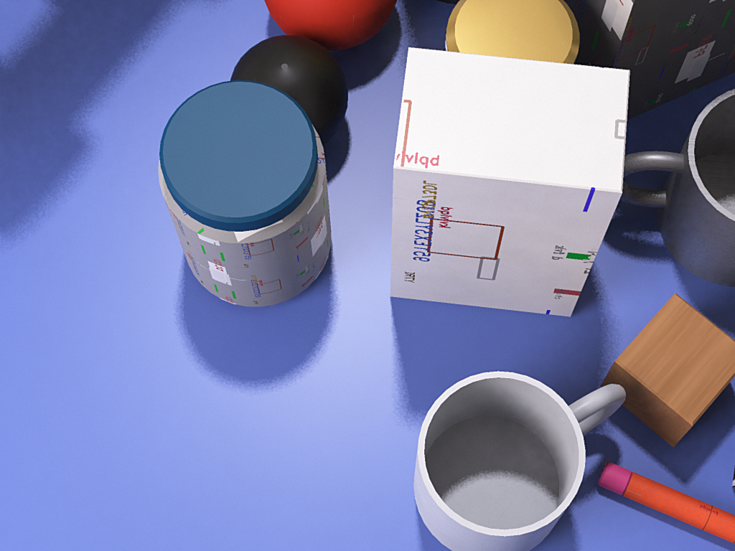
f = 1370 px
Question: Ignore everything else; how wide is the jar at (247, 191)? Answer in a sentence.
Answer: Width-wise, the jar at (247, 191) comes in at 3.1 in.

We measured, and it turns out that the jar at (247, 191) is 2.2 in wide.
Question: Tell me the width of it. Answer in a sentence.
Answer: The span of the jar at (247, 191) from edge to edge is 2.2 in.

